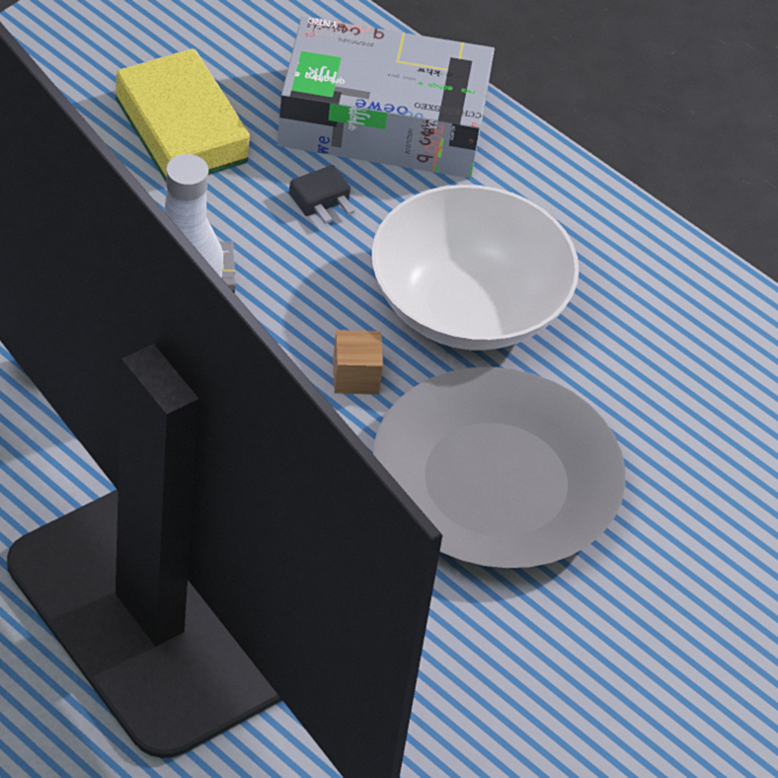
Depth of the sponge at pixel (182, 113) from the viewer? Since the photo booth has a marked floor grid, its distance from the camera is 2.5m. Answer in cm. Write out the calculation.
Depth ~ 250.0 cm (your figure)
There's nothing to calculate: the depth is 250.0 cm.
